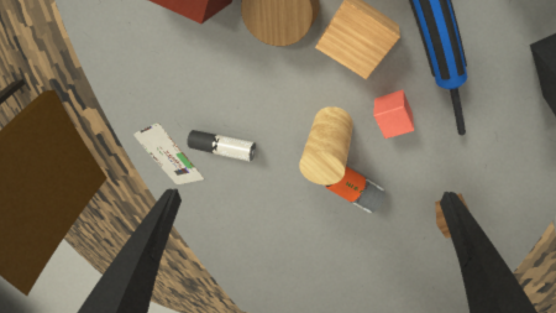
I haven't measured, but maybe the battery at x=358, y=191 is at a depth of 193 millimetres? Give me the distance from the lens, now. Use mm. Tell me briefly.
262 millimetres from the camera.

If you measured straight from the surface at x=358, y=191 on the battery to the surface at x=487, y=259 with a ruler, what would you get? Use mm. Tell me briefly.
189 millimetres or so.

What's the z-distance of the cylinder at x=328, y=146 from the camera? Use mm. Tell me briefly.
Estimated at 205 millimetres.

